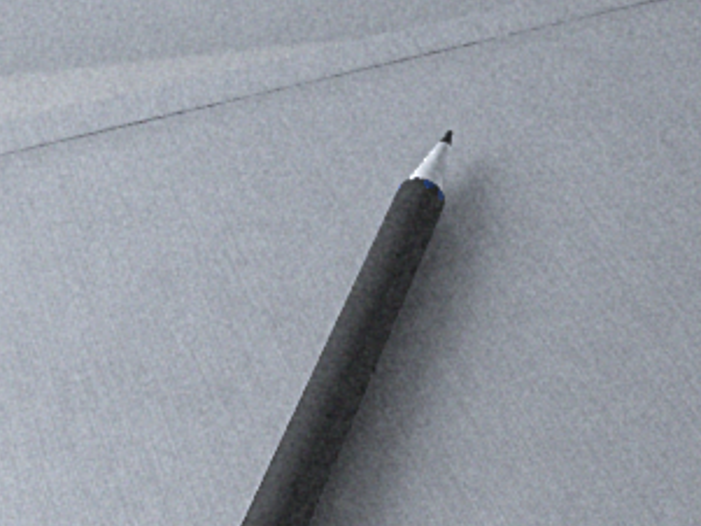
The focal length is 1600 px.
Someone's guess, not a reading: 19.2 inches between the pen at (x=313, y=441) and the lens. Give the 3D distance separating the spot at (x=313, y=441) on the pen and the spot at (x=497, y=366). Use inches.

Approximately 1.6 inches

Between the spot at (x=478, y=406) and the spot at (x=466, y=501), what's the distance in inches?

Approximately 0.9 inches

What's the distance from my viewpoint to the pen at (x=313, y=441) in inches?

Approximately 10.1 inches

